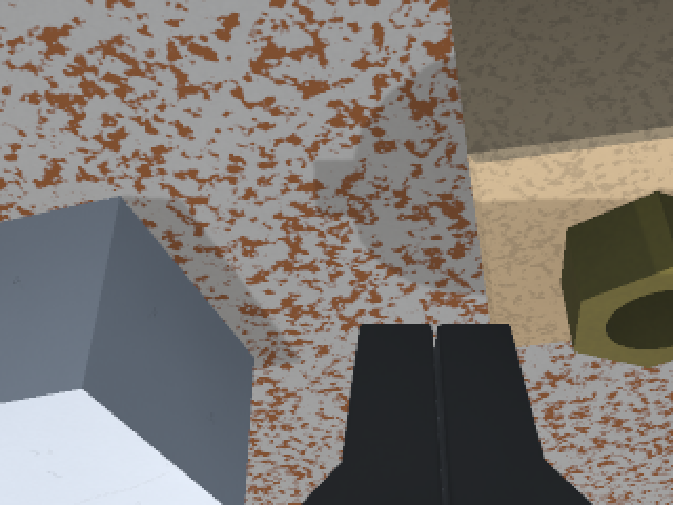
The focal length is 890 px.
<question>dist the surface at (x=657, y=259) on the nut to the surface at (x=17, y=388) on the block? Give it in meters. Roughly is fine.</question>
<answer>0.09 m.</answer>
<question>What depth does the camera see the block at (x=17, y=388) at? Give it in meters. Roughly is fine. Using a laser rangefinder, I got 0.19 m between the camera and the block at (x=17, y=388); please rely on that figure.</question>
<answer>0.19 m.</answer>
